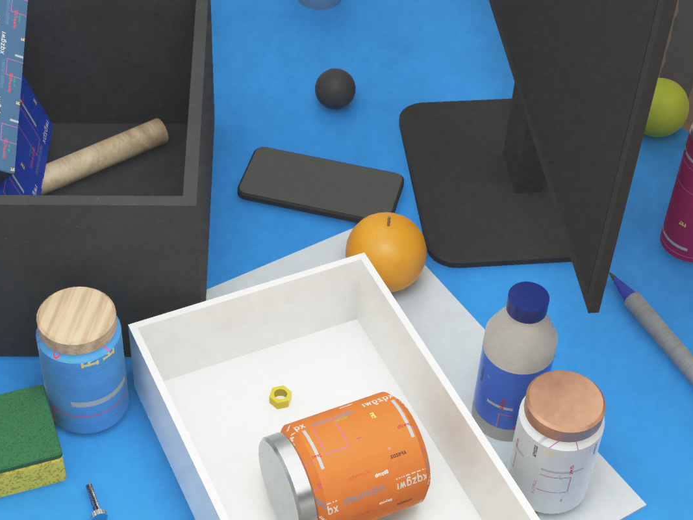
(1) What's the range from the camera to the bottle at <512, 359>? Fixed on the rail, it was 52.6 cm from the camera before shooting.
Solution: 52.6 cm
